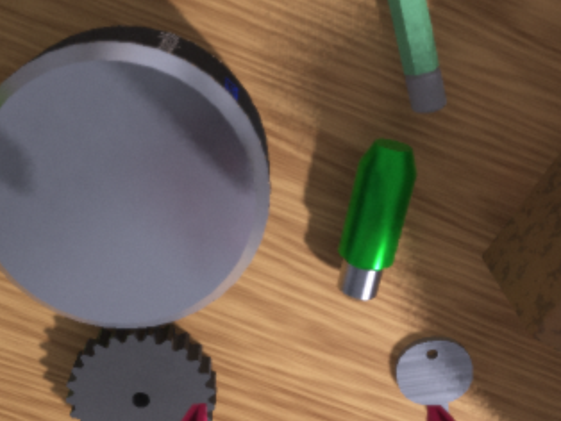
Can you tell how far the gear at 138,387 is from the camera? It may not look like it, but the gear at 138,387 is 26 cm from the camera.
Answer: 26 cm.
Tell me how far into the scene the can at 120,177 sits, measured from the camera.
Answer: 20.5 cm from the camera.
